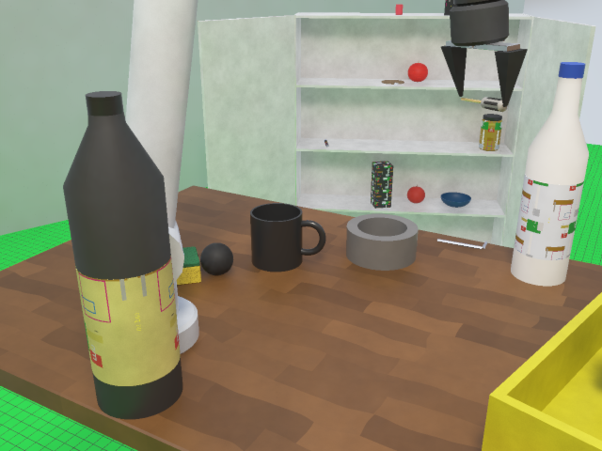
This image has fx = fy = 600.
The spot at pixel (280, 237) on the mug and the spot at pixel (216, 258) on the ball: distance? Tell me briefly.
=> roughly 9.6 centimetres
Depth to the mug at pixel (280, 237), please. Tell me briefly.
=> 87.1 centimetres.
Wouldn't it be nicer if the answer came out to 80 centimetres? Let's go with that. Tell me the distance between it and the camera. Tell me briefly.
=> About 87.1 centimetres.
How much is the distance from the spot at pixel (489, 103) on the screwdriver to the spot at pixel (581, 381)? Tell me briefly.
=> 32.2 centimetres
